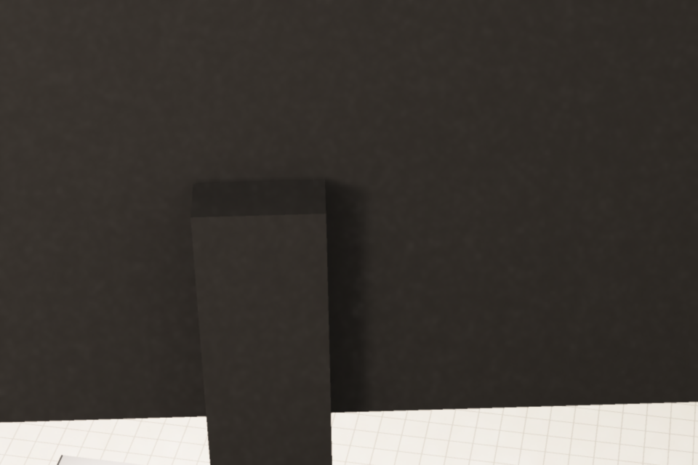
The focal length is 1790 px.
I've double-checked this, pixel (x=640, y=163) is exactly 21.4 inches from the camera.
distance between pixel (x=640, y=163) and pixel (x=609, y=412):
43.6 inches.
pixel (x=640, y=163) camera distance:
21.4 inches.
